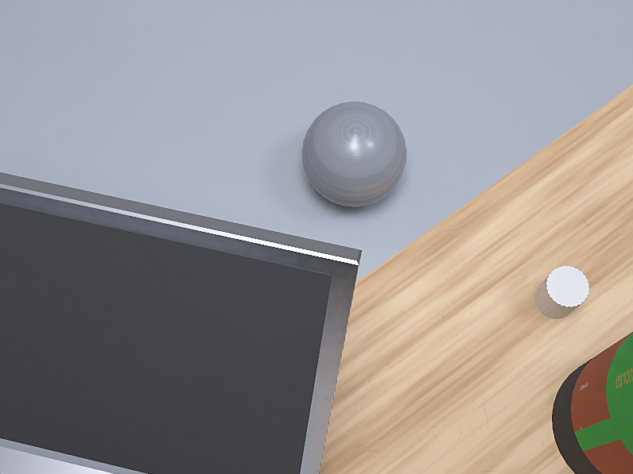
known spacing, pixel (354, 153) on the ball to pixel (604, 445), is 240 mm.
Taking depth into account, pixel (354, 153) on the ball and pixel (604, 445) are 240 mm apart.
